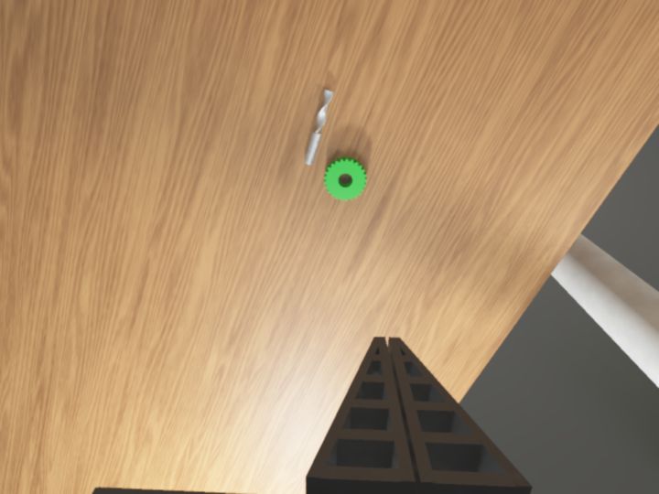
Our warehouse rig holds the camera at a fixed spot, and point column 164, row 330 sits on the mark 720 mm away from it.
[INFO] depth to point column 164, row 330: 720 mm
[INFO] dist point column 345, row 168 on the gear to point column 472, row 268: 256 mm
